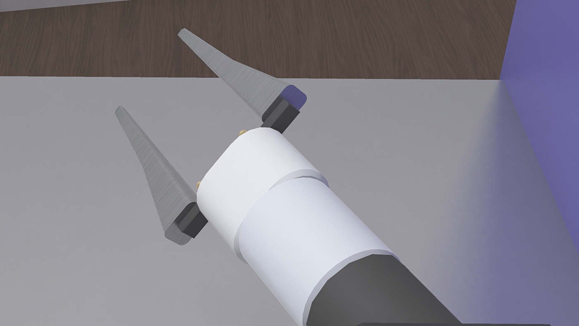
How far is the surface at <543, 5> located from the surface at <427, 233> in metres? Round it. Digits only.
0.26
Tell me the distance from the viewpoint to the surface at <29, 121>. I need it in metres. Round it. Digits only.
0.98
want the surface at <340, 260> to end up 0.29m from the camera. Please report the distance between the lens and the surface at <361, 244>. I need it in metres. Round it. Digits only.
0.44
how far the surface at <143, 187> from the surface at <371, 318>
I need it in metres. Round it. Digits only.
0.53
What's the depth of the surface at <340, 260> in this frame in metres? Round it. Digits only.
0.43
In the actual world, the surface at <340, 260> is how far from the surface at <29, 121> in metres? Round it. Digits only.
0.62
